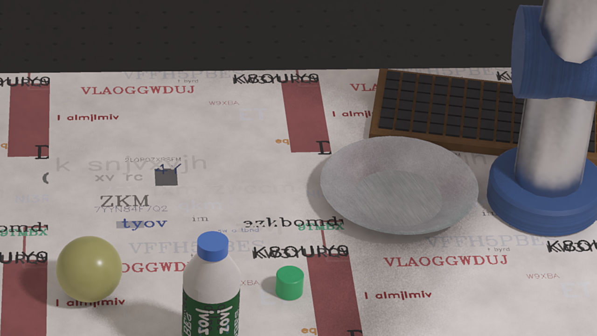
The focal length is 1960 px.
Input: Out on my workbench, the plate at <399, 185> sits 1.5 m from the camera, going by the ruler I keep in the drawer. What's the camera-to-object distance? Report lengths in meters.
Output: Depth: 1.5 m.
